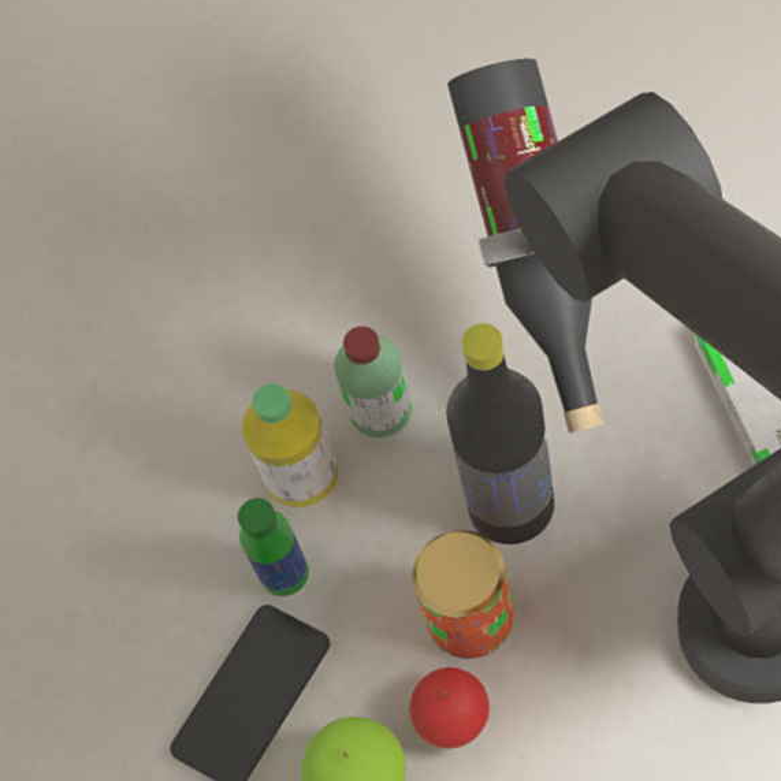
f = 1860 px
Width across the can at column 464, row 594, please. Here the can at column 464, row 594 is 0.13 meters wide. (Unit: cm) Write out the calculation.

True size = 13.0 cm (given)
Answer: 13.0 cm
